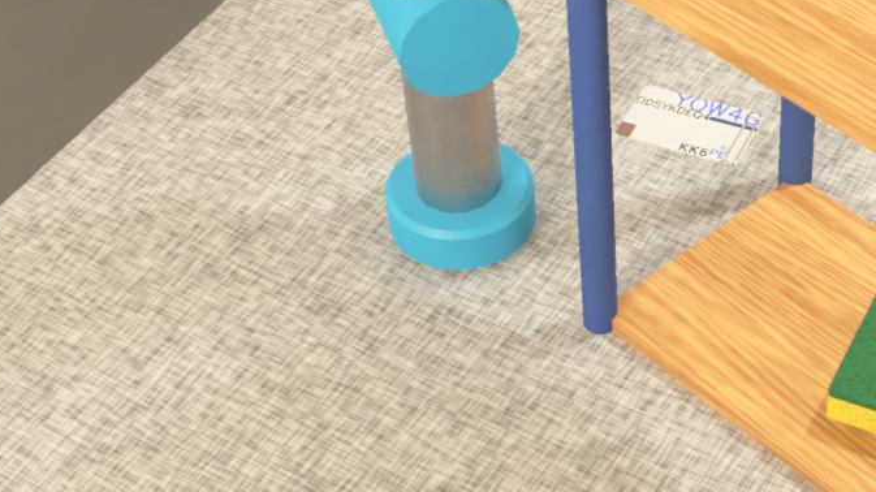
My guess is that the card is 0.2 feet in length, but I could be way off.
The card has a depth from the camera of 4.4 feet.
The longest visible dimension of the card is 0.3 feet.
